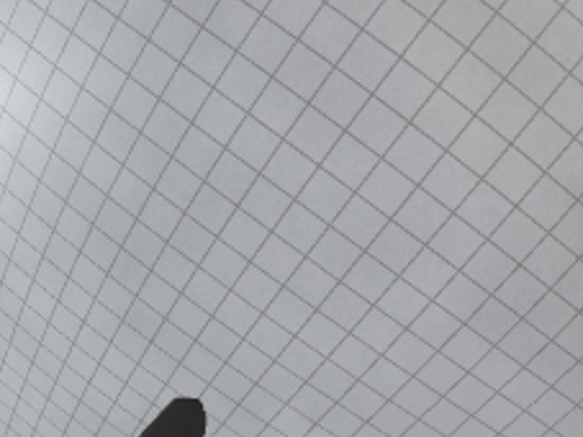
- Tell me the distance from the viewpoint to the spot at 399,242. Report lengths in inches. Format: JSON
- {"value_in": 4.5}
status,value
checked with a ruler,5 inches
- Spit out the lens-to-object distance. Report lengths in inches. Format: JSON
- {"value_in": 5}
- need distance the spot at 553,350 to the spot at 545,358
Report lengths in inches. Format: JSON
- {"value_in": 0.1}
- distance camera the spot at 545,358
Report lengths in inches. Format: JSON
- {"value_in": 5}
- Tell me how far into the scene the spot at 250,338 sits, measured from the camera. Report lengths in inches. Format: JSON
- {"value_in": 5.7}
